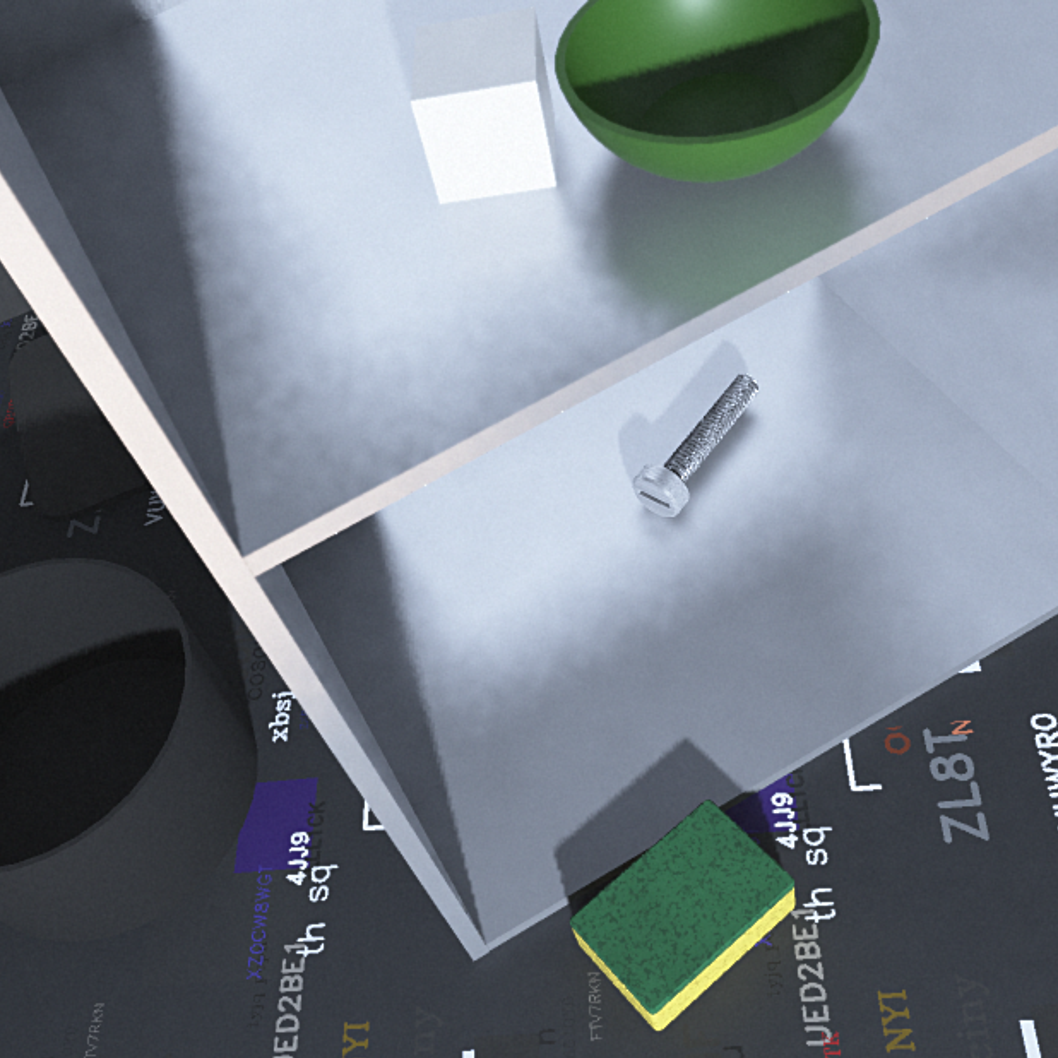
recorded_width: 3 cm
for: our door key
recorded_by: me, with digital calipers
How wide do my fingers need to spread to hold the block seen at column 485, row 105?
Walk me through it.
Distance from the camera ~ 36.9 cm
Edge pixels: (417, 118), (551, 95)
Apparent size = sqrt((551 - 417)**2 + (118 - 95)**2) = 136 px
Focal length ~ 1280 px
Physical size = distance from the camera * apparent size / focal length = 36.9 * 136 / 1280 = 3.9 cm
